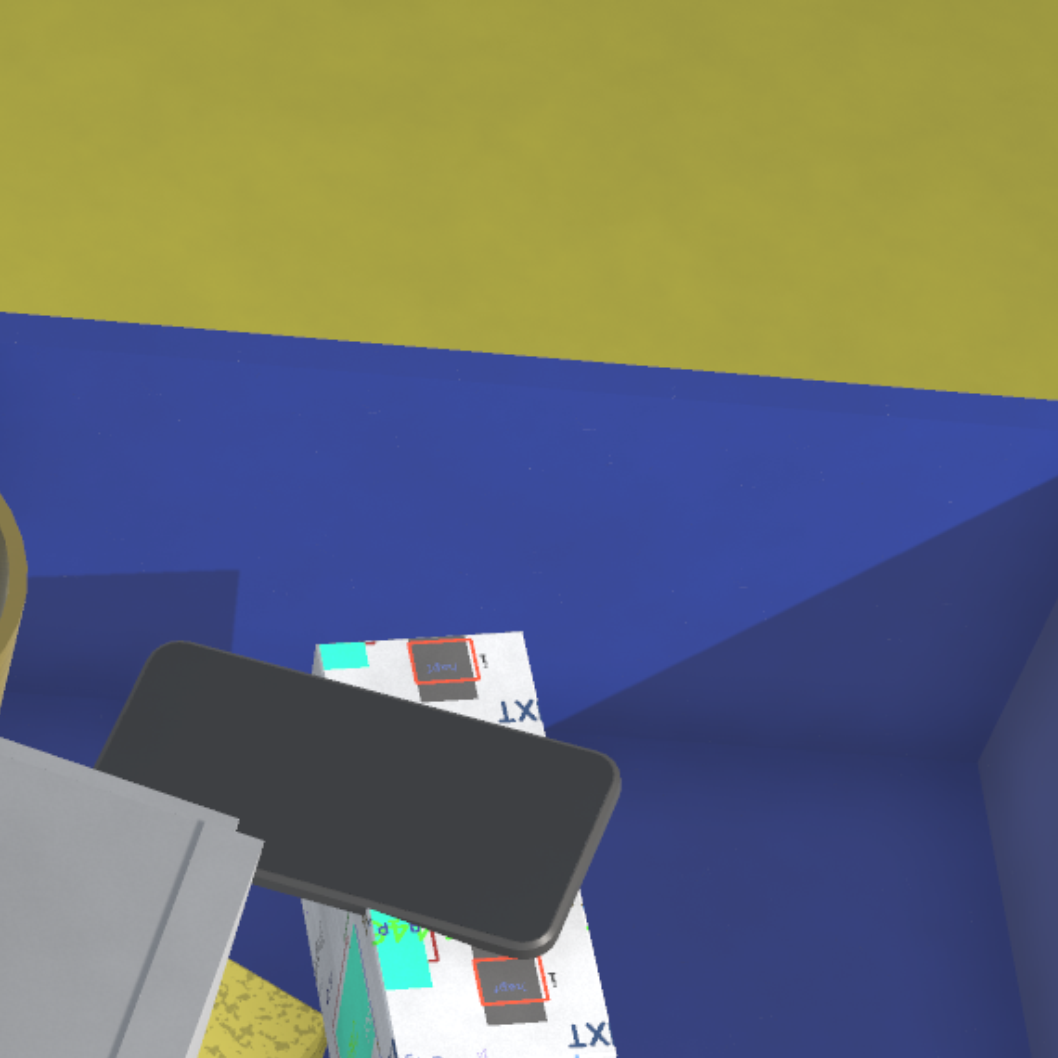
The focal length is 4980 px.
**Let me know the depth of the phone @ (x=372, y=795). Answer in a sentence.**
The scene depth at the phone @ (x=372, y=795) is 147 centimeters.

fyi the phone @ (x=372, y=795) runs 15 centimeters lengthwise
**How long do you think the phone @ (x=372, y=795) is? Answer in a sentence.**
The true length of the phone @ (x=372, y=795), not its pixel size, is 15 centimeters.

